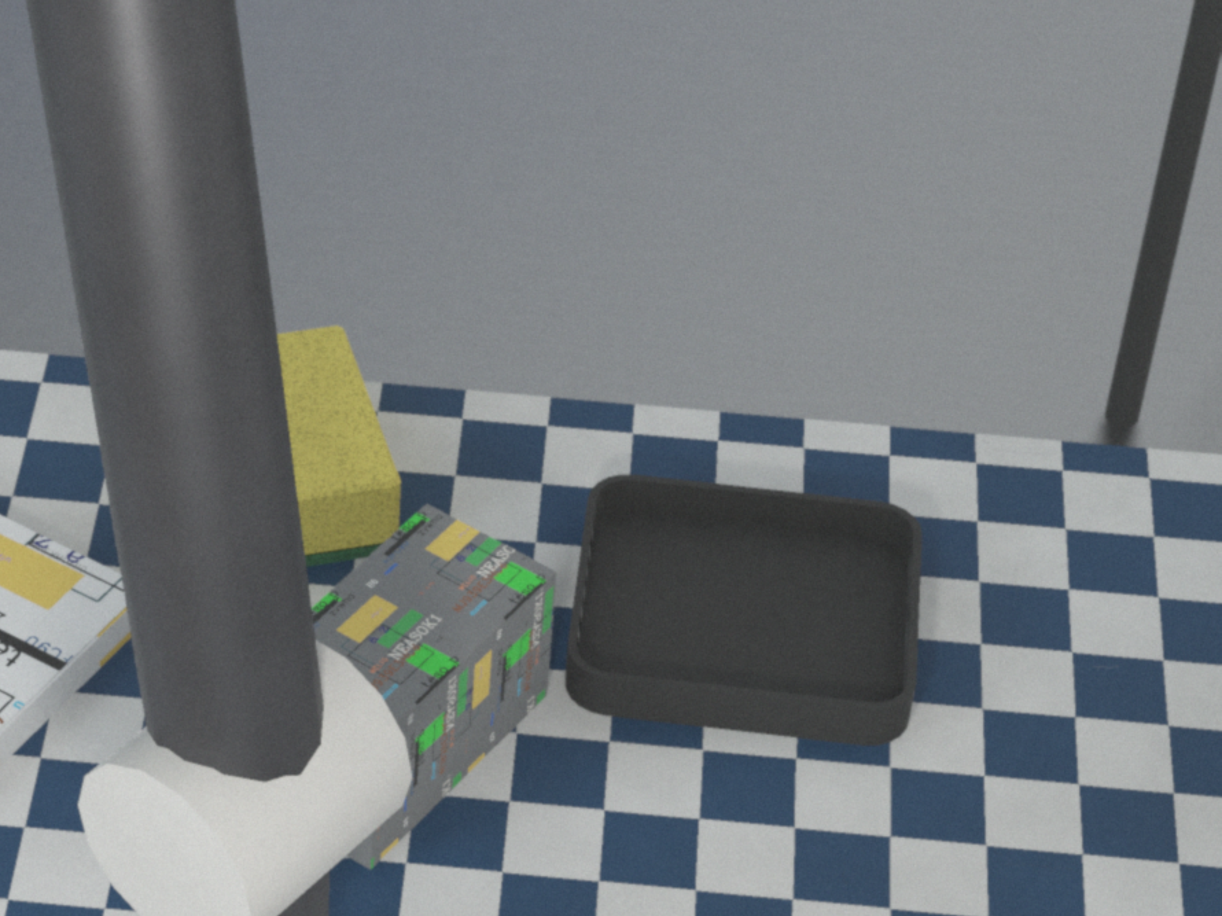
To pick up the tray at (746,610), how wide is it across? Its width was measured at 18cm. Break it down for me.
Actual size = 18.0 cm, as given
No estimate is needed, so the answer is 18.0 cm.
